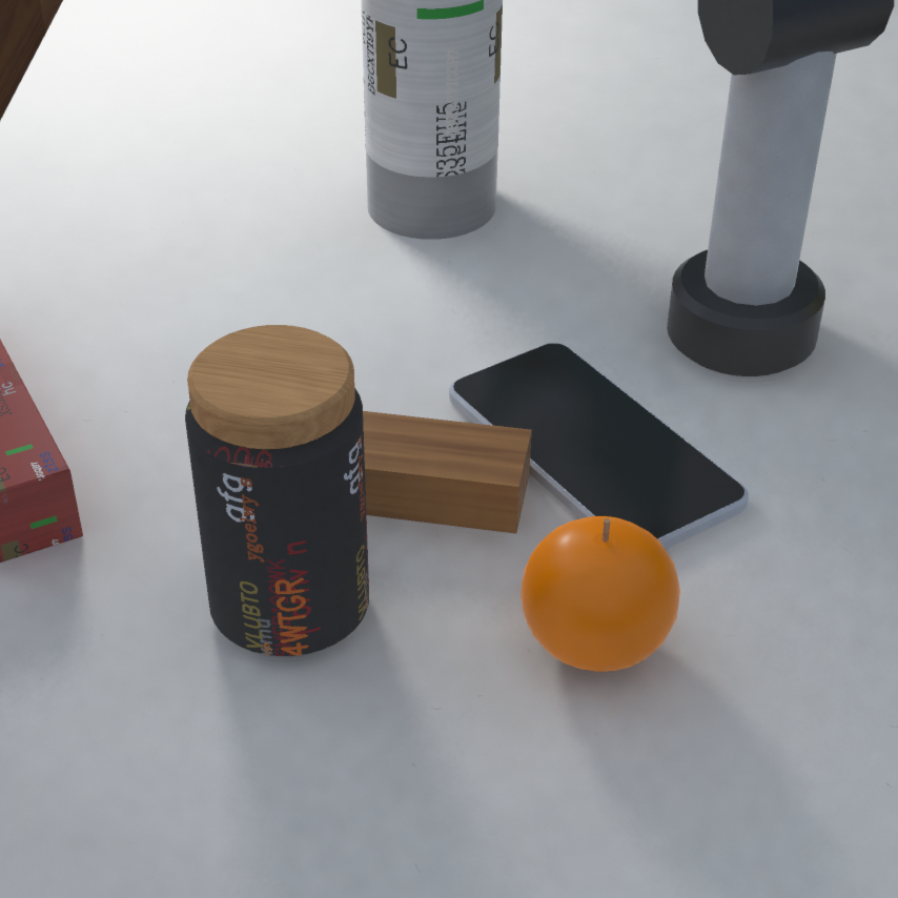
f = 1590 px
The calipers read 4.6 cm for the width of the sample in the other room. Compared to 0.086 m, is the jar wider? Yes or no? no
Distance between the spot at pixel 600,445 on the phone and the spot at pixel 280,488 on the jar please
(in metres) 0.212 m
